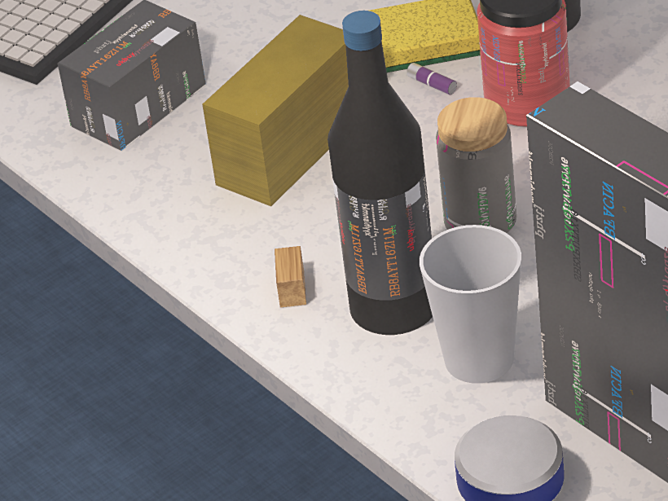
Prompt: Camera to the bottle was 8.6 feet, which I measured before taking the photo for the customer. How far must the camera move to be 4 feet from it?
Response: 4.6 feet

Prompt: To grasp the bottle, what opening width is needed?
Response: 0.3 feet

